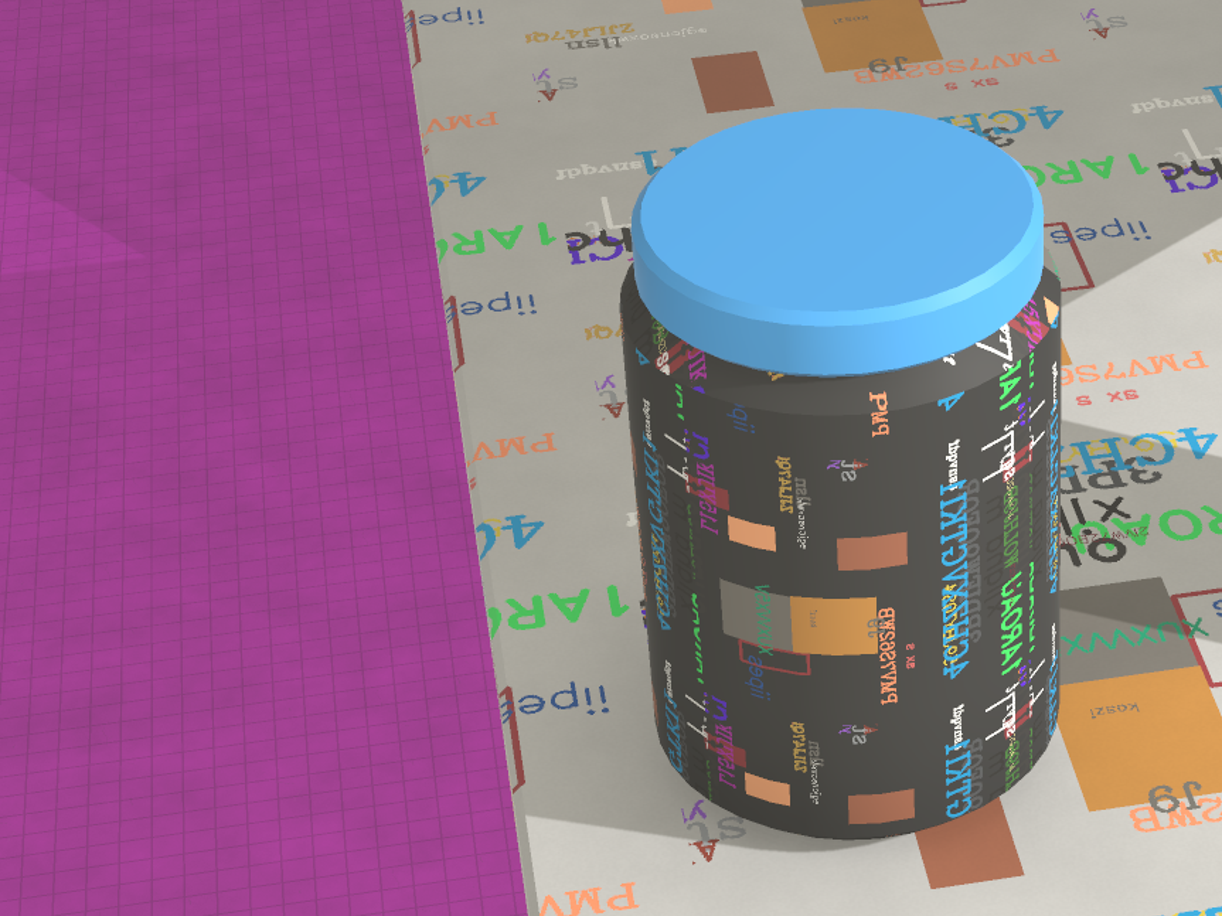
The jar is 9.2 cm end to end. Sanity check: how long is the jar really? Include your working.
True size ≈ 9.2 cm (as stated)
There's nothing to calculate: the length is 9.2 cm.
